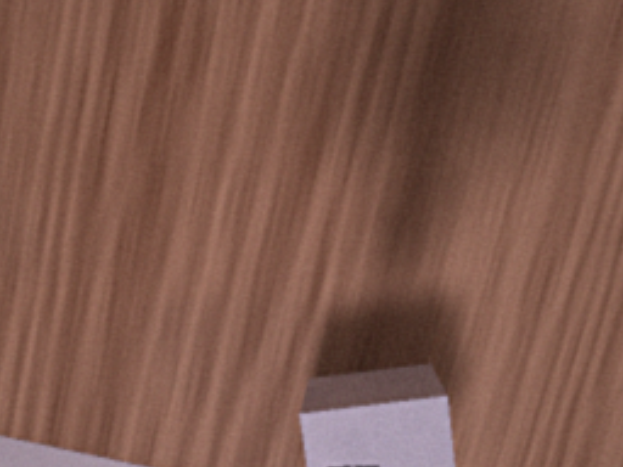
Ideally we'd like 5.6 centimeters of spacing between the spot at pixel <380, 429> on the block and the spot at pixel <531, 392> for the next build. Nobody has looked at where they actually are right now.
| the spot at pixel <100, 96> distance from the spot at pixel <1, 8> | 4.9 centimeters |
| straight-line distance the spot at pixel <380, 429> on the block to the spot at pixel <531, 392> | 7.9 centimeters |
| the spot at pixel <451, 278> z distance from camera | 22.7 centimeters |
